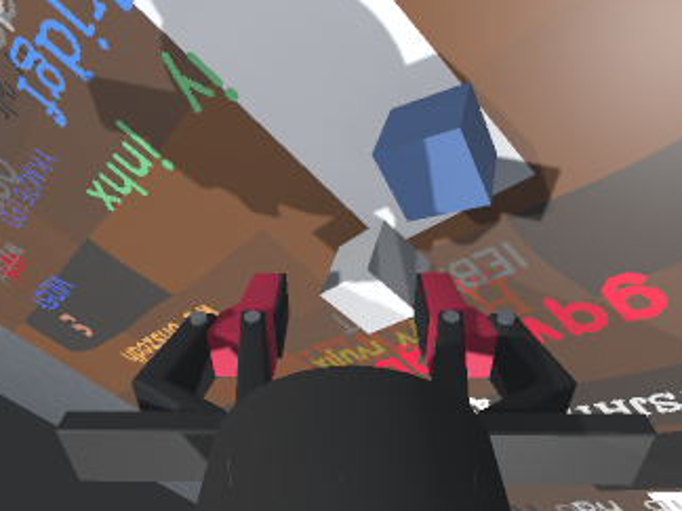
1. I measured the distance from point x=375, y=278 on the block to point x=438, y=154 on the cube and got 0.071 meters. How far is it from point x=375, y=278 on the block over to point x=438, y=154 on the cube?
0.071 meters
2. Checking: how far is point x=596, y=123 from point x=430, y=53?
~0.065 meters
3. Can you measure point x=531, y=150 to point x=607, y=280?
~0.08 meters
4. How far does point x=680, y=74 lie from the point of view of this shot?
~0.157 meters
